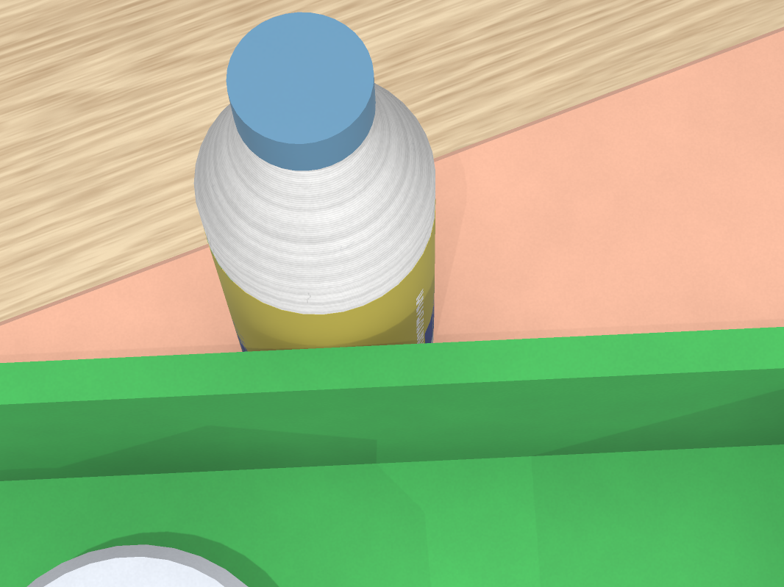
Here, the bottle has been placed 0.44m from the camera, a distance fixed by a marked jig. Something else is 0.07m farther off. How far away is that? That comes to 0.51m.
